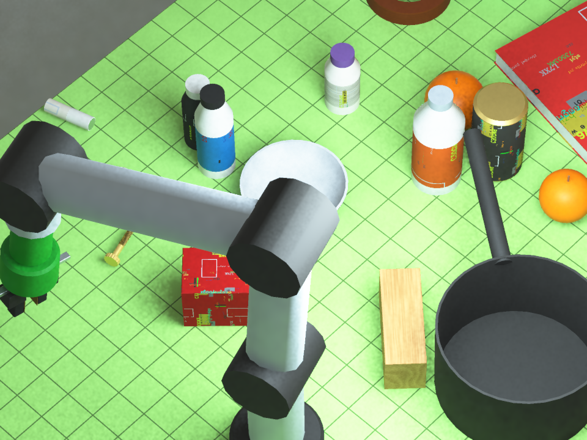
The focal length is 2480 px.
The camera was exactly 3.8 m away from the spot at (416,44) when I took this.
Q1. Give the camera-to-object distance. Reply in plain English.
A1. The depth is 3.8 m.

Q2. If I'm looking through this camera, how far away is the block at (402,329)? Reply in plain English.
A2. It's 3.43 m away.

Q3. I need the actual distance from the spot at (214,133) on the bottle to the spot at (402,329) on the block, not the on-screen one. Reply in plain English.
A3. Straight line: 0.41 m.

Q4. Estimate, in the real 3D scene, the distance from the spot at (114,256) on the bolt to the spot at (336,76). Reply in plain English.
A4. 0.43 m

